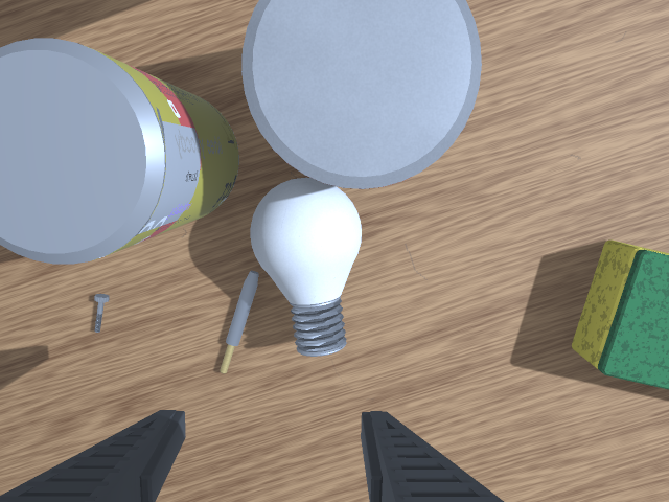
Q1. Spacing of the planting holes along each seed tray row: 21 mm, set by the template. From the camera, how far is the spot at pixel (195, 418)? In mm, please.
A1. The depth of the spot at pixel (195, 418) is 295 mm.

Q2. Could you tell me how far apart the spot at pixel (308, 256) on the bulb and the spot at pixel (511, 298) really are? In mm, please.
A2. Measured in 3D, the distance from the spot at pixel (308, 256) on the bulb to the spot at pixel (511, 298) is 123 mm.

